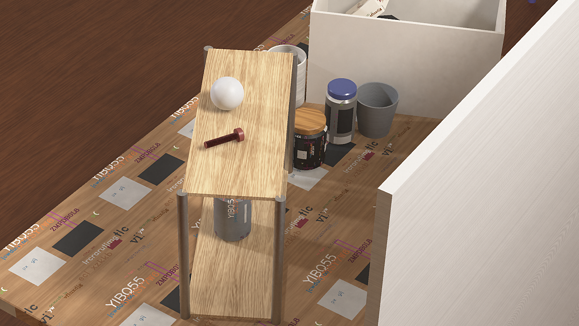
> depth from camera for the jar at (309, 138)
239 centimeters
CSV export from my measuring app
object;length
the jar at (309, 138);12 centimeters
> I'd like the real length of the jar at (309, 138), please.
12 centimeters
